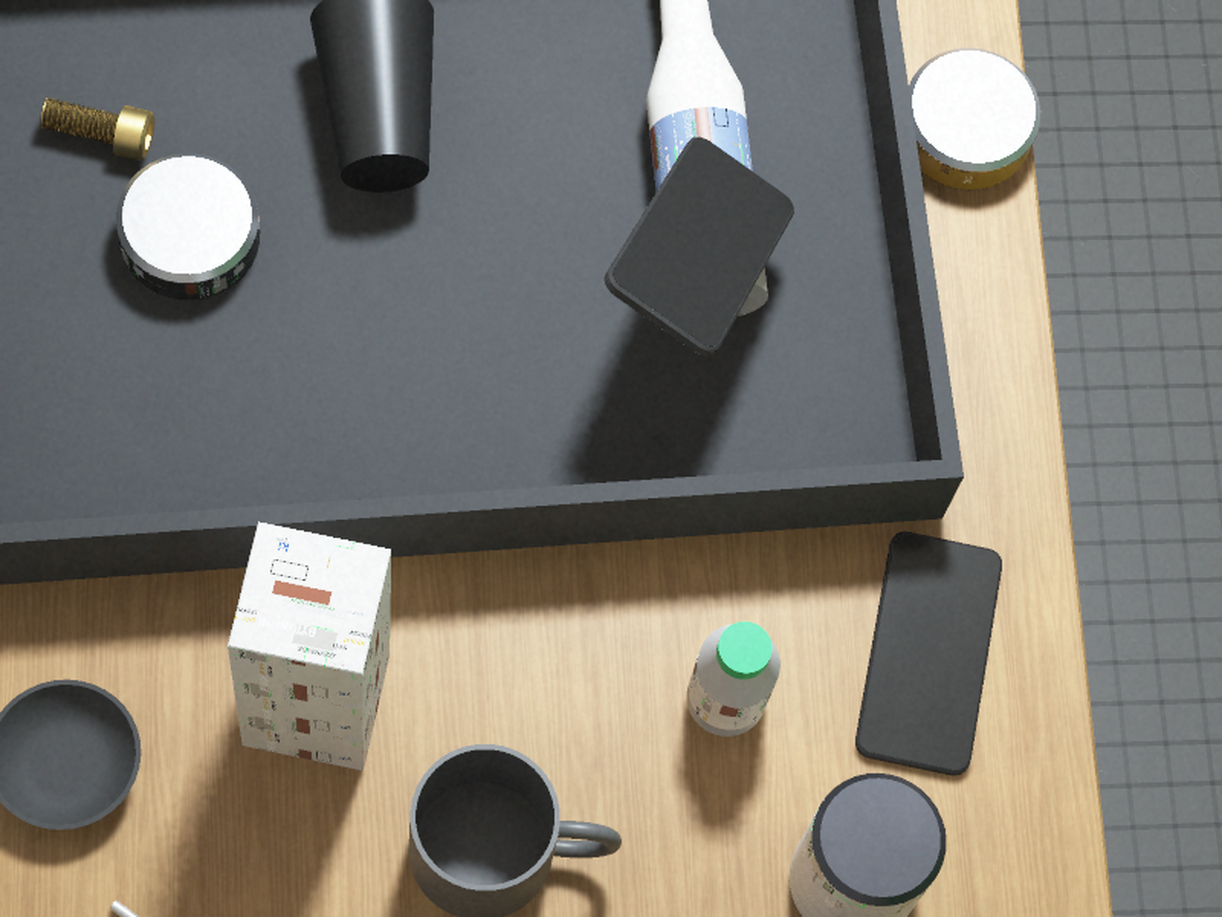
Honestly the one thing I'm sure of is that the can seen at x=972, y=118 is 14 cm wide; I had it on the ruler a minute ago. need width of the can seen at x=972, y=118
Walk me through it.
True size ≈ 14.0 cm, as given
So the width is 14.0 cm.
